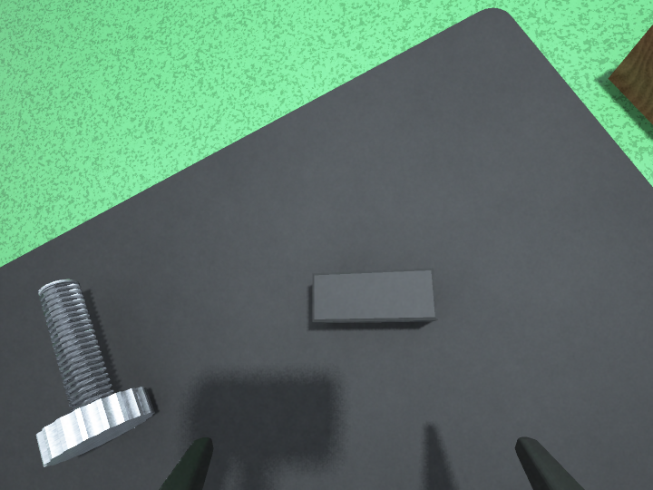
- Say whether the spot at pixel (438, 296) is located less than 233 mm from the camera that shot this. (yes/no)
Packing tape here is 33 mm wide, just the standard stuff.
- yes
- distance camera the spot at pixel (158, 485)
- 189 mm
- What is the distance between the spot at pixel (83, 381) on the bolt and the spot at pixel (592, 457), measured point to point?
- 241 mm
